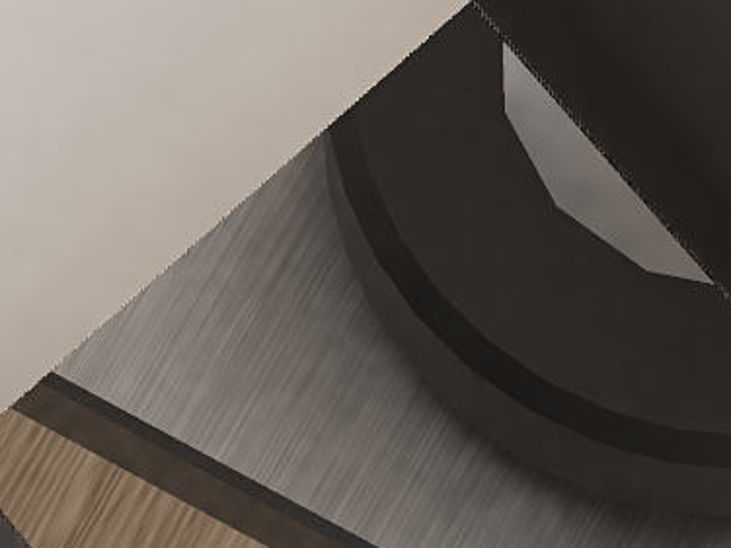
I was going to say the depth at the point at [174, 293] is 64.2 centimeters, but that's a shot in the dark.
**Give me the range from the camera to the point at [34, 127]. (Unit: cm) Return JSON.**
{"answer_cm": 46.2}

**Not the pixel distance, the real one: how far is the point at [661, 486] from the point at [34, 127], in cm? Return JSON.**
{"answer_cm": 28.6}

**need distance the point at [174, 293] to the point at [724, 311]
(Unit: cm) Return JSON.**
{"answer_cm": 8.9}

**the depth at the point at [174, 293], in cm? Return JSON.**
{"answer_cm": 76.1}

